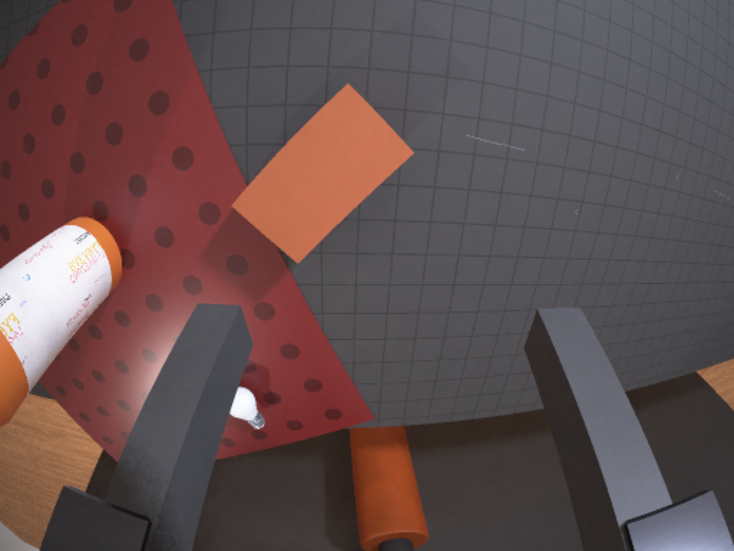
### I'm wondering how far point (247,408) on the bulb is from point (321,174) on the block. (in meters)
About 0.174 meters.

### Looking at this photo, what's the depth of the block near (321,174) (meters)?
About 0.159 meters.

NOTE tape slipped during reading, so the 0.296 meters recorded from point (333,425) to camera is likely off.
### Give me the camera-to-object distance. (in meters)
About 0.282 meters.

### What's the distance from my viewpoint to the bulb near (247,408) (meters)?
About 0.239 meters.

